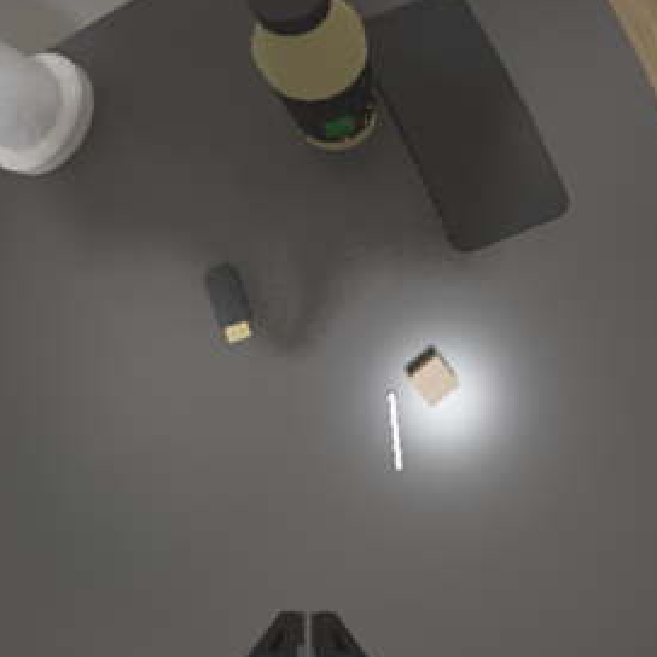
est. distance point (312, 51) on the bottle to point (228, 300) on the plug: 17 centimeters
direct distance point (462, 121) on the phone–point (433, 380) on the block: 15 centimeters
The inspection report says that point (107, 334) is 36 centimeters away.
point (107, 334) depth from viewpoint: 36 centimeters
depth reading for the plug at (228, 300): 34 centimeters
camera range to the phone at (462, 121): 31 centimeters
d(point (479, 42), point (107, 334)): 32 centimeters
